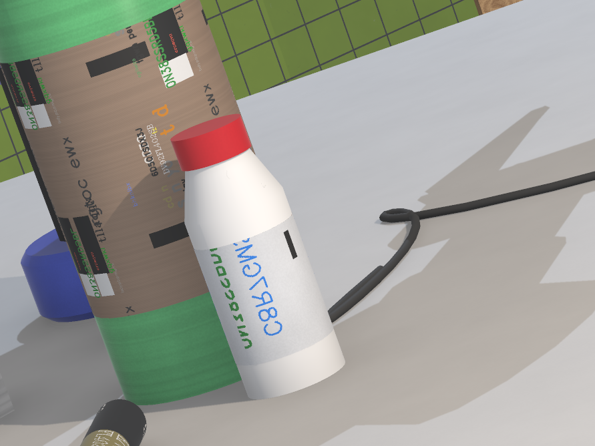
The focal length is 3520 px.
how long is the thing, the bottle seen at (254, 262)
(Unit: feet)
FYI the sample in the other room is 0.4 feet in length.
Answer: 0.4
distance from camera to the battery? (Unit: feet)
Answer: 4.5
